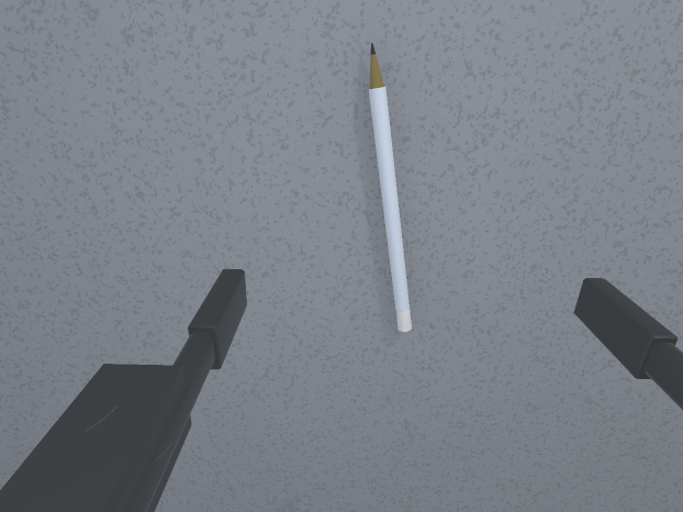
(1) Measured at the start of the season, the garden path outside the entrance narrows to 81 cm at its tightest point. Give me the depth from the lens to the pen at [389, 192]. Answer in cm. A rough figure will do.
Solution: Maybe 20 cm.
